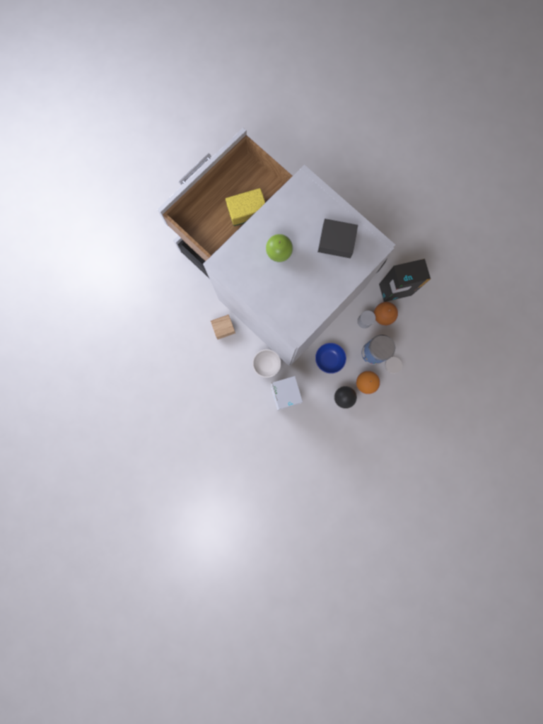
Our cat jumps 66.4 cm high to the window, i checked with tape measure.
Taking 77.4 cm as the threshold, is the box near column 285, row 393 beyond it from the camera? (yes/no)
yes
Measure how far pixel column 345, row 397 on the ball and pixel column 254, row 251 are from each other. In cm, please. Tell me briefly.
Somewhere around 48.7 cm.
